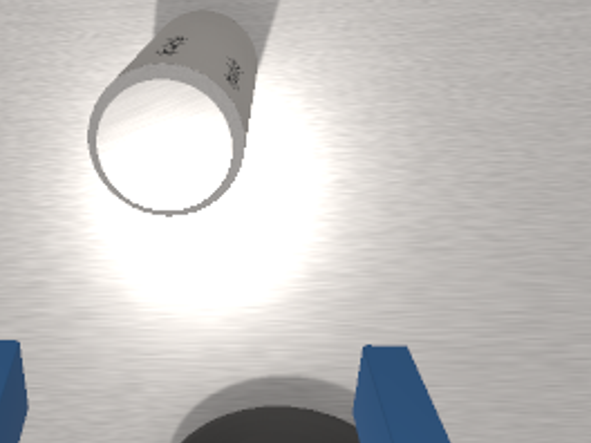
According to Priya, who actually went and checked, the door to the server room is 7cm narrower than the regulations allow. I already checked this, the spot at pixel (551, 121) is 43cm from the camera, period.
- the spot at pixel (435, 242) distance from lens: 46cm
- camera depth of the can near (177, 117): 27cm
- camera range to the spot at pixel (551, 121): 43cm
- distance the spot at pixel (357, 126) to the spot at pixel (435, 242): 9cm
